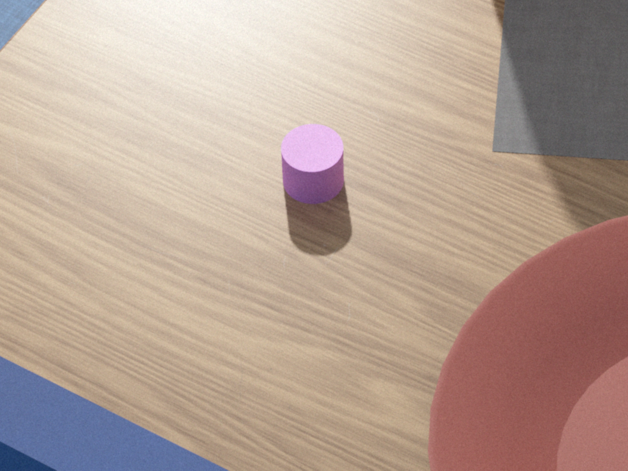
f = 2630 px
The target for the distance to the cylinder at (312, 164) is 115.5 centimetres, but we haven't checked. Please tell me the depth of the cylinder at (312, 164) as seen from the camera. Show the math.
True size: about 2.4 cm
Opposite edges: (282, 164), (343, 163)
Size in pixels = sqrt((343 - 282)^2 + (164 - 163)^2) = 61 px
Distance from the camera = focal length * true size / size in pixels = 2630 * 2.4 / 61 = 103.5 cm
